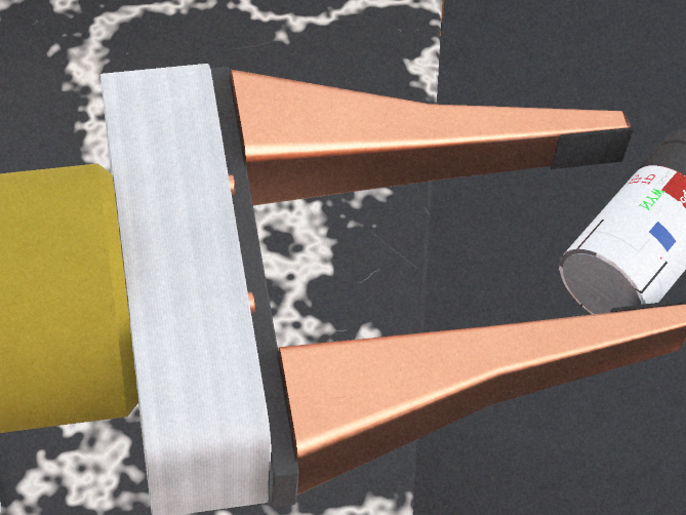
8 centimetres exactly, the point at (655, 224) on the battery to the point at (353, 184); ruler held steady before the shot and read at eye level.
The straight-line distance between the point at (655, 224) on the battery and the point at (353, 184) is 8 centimetres.
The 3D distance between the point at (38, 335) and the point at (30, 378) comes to 1.1 centimetres.
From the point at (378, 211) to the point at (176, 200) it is 44.4 centimetres.
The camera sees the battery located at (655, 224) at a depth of 40 centimetres.
